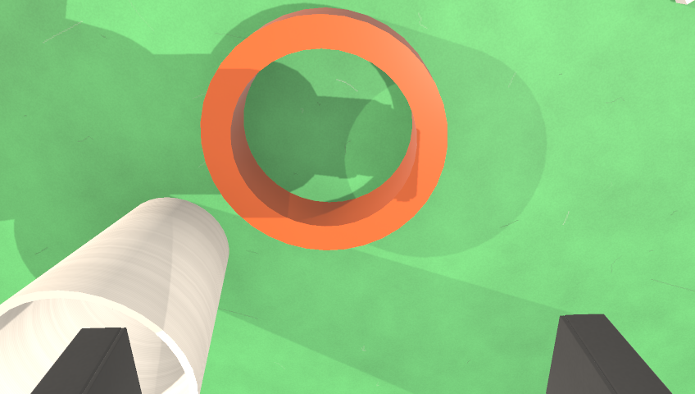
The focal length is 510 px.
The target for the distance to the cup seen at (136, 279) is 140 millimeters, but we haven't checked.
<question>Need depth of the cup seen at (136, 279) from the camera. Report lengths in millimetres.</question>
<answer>176</answer>
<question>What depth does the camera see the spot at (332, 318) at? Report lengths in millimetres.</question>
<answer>276</answer>
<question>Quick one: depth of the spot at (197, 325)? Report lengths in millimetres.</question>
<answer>188</answer>
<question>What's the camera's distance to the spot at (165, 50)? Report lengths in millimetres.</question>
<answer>218</answer>
